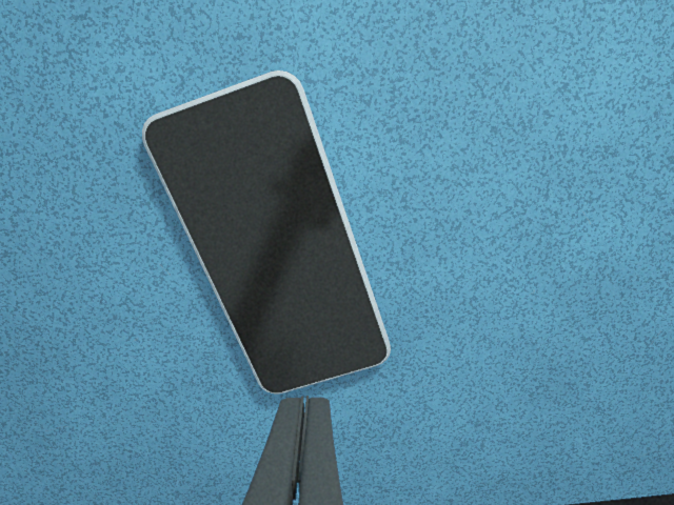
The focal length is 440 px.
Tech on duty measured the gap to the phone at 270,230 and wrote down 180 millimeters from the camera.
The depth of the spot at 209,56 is 164 millimeters.
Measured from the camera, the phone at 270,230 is 180 millimeters away.
